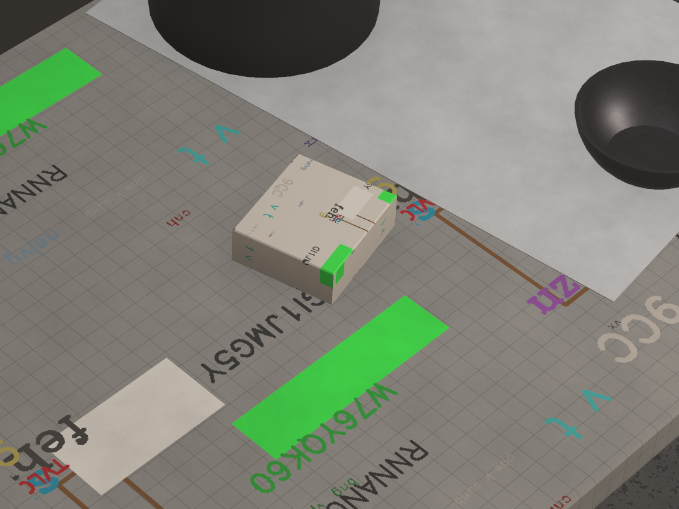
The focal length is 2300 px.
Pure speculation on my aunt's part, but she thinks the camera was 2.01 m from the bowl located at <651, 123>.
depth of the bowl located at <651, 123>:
1.56 m
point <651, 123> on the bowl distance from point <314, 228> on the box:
0.26 m
